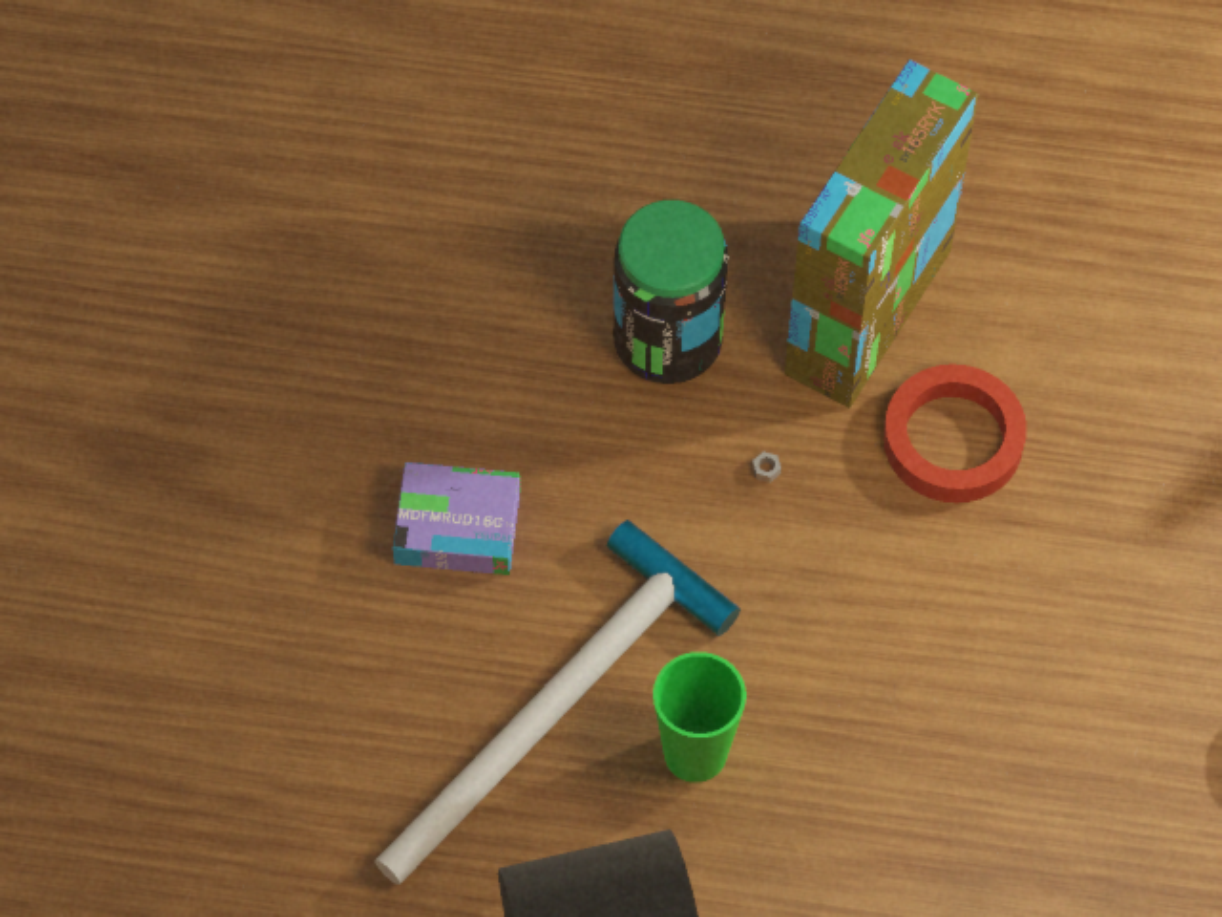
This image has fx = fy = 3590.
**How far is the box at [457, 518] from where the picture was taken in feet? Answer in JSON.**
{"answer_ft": 8.8}

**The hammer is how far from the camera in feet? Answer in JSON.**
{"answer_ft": 8.6}

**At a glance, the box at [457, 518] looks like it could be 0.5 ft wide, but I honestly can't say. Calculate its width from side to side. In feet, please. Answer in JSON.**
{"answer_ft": 0.3}

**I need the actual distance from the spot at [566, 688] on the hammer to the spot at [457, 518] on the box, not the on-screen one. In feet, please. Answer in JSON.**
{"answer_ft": 0.5}

